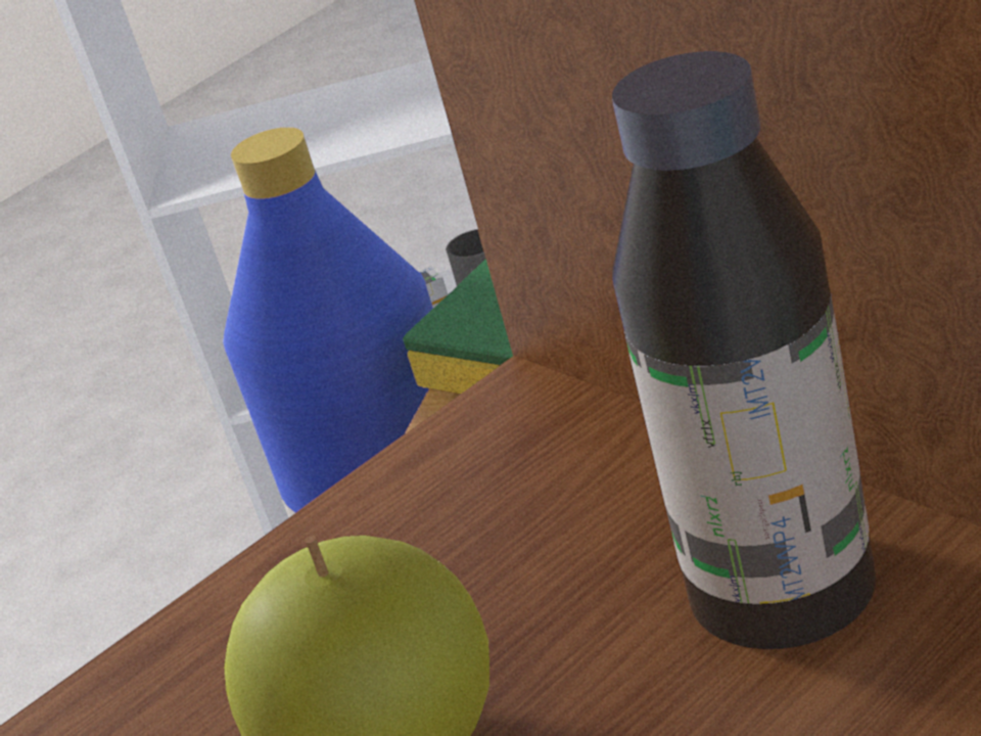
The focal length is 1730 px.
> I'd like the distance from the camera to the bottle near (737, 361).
0.377 m
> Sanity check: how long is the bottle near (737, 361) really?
0.146 m
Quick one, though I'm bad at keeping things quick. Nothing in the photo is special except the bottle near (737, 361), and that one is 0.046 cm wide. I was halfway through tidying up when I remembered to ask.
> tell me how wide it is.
0.046 cm can't be right. It looks like about 0.046 m.
